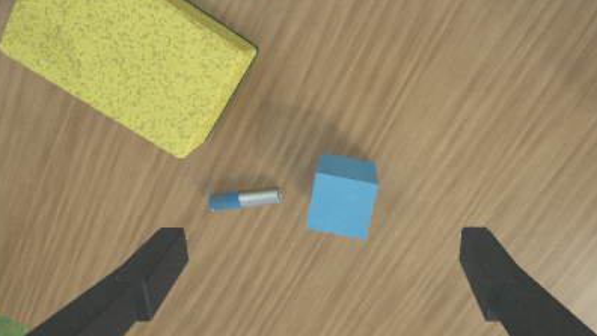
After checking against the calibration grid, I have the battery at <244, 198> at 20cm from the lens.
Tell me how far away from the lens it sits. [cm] 20 centimetres
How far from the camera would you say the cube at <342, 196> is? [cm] approximately 17.2 centimetres
